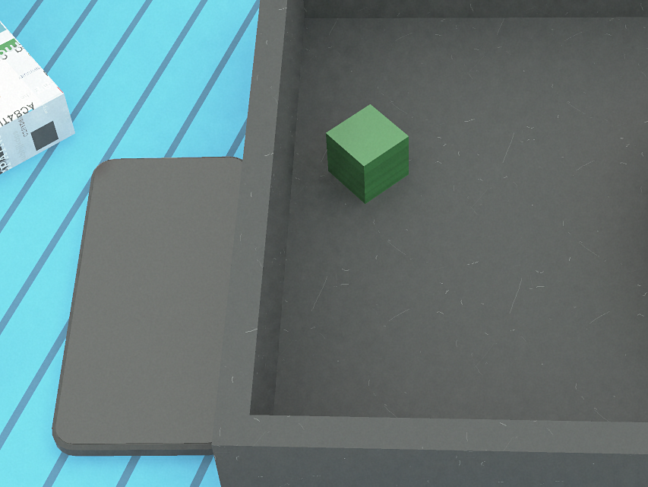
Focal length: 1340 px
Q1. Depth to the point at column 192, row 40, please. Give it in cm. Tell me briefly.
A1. Measured from the camera, the point at column 192, row 40 is 68.9 centimetres away.

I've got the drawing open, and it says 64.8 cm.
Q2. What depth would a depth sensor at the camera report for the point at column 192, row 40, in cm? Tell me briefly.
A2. The point at column 192, row 40 is at a depth of 64.8 centimetres.

